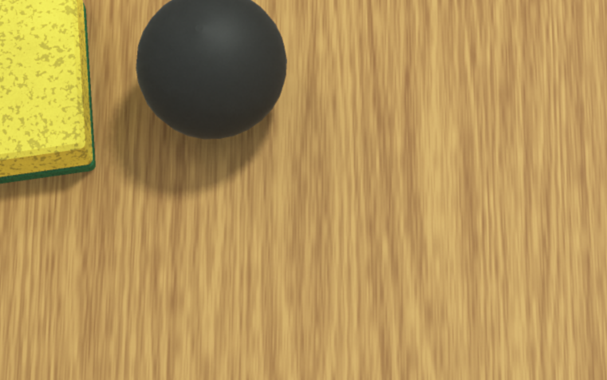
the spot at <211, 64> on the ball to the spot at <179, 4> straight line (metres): 0.03
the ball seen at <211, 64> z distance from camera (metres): 1.02
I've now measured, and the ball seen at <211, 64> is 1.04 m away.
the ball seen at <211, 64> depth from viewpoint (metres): 1.04
